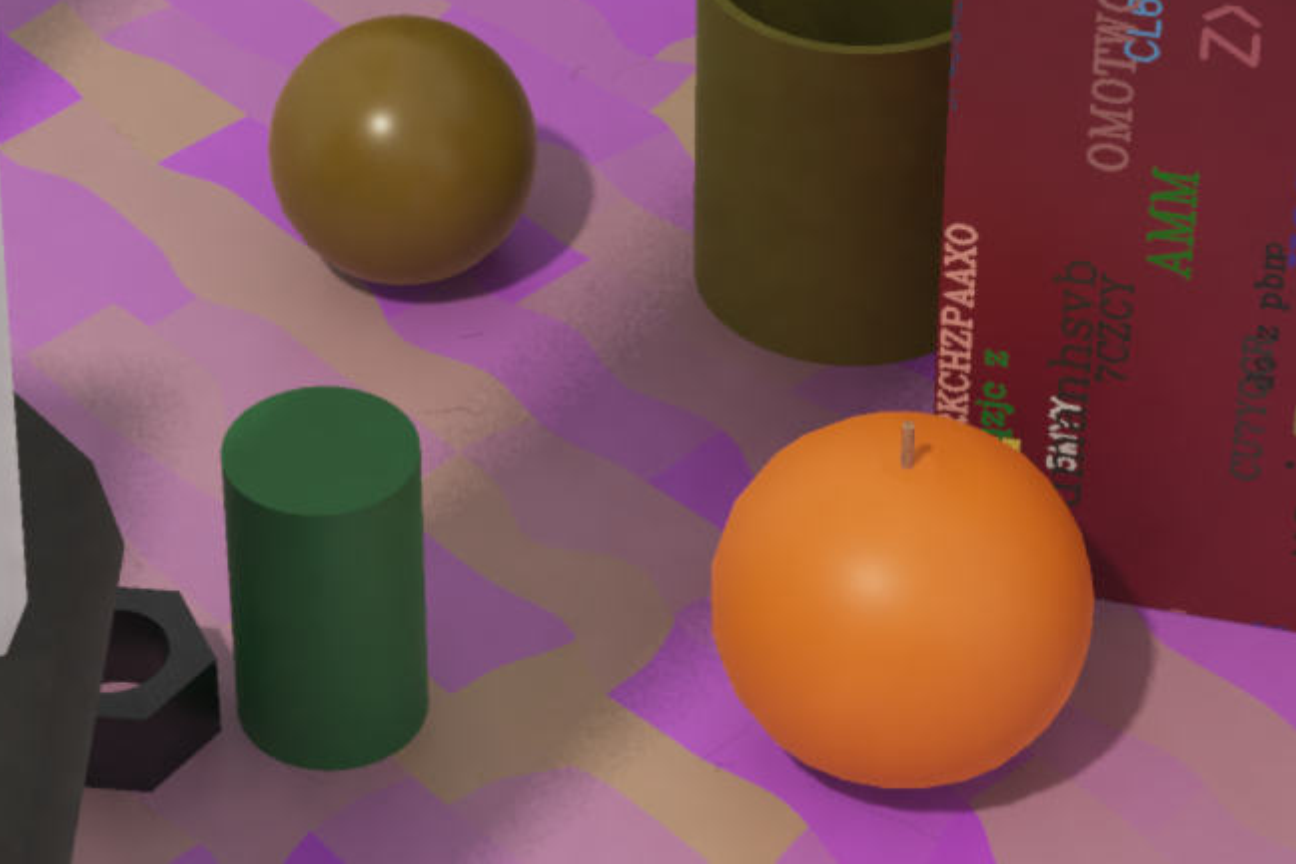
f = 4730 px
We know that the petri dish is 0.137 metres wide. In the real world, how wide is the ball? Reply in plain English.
The width of the ball is 0.06 metres.

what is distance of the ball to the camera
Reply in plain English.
The distance between the lens and the ball is 1.05 metres.

